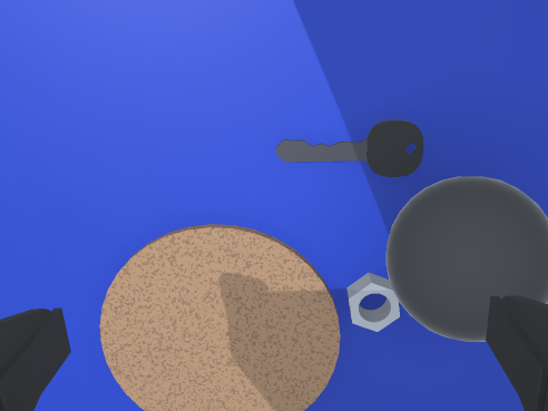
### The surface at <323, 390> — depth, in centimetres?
22.8 cm

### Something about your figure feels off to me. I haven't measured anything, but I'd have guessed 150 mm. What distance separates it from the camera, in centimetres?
22.8 cm

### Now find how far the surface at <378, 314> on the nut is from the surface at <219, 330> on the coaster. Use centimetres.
6.6 cm

